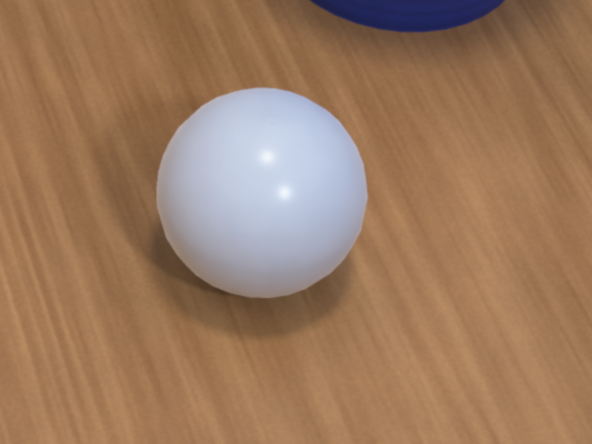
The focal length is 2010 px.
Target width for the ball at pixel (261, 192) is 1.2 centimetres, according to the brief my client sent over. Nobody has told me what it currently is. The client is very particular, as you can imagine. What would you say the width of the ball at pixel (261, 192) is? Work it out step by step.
Depth ≈ 37.3 cm
Opposite edges: (188, 119), (336, 266)
Apparent size = √((336 - 188)² + (266 - 119)²) = 209 px
Real size = depth · apparent size / focal length = 37.3 · 209 / 2010 = 3.9 cm
